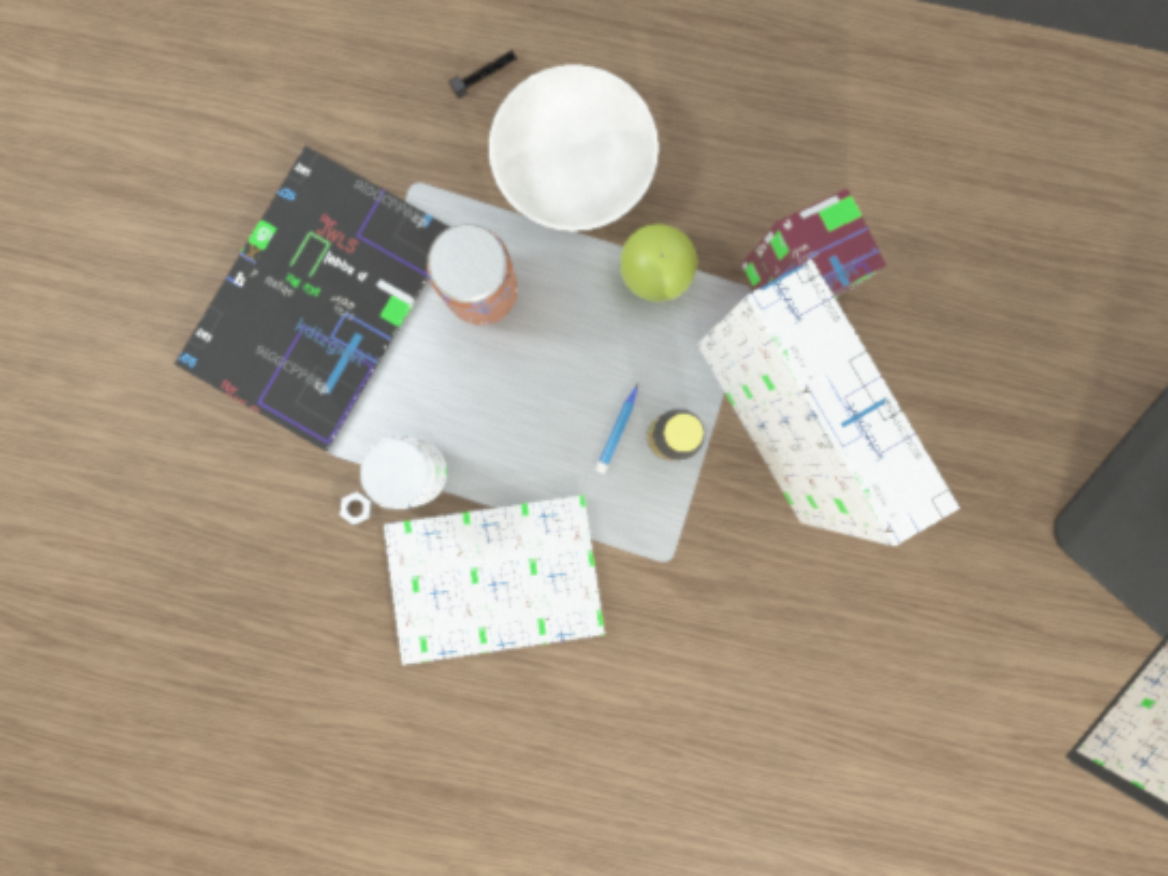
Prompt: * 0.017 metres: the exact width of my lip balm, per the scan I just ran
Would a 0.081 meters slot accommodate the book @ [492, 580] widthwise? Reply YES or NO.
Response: NO

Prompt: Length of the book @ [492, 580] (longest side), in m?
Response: The longest visible dimension of the book @ [492, 580] is 0.184 meters.

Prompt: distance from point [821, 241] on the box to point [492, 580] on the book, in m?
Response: A string stretched from point [821, 241] on the box to point [492, 580] on the book would measure 0.426 meters.

